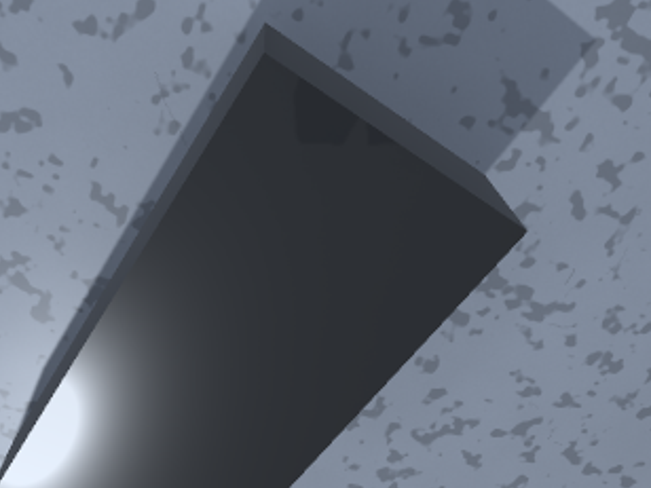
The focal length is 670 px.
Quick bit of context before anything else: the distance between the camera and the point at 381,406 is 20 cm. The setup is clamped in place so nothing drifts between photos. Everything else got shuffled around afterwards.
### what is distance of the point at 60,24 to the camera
14.6 cm.

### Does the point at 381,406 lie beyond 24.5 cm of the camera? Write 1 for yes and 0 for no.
0

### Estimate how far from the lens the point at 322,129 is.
12.8 cm.

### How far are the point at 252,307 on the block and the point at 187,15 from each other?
6.4 cm.

